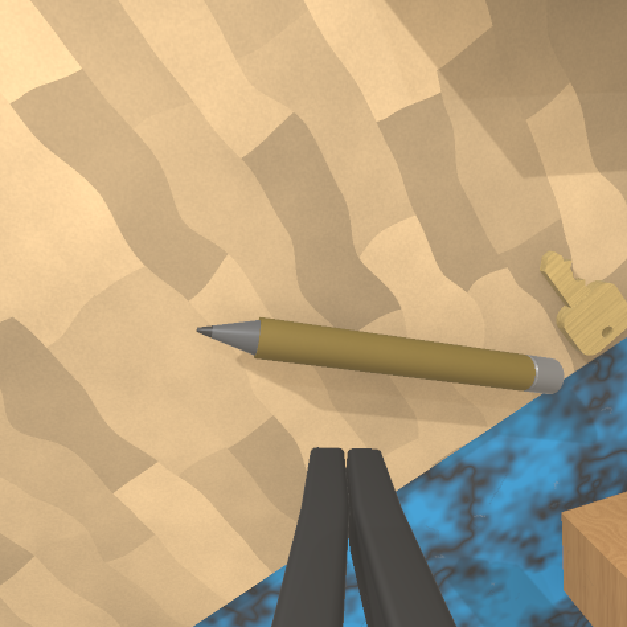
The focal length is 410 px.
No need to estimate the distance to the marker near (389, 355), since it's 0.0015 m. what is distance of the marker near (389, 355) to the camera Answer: 0.0015 m can't be right. It looks like about 0.116 m.
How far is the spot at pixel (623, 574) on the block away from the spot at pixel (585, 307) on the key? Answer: 0.089 m
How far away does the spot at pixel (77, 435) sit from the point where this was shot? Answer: 0.119 m
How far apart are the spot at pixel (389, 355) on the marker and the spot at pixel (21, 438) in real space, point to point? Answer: 0.108 m
